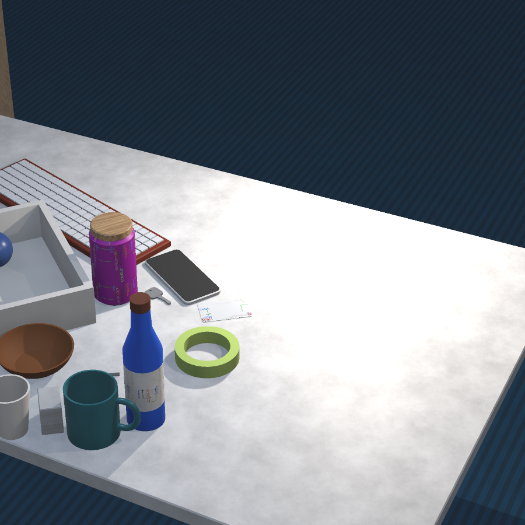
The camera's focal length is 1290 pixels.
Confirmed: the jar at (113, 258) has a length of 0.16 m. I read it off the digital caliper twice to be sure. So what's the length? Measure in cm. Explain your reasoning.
Actual size ≈ 16.0 cm, as given
So the length is 16.0 cm.
